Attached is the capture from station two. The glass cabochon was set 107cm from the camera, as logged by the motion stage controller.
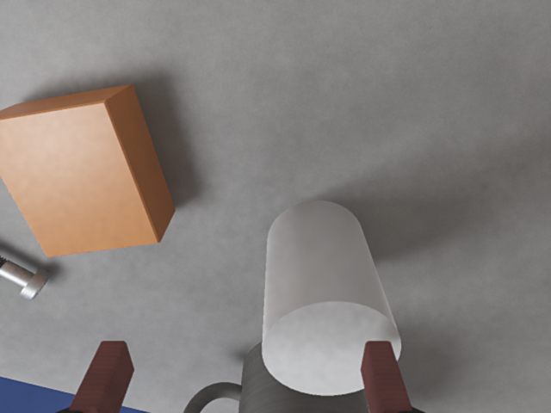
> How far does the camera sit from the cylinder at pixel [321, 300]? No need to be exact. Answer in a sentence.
It's about 14cm away.
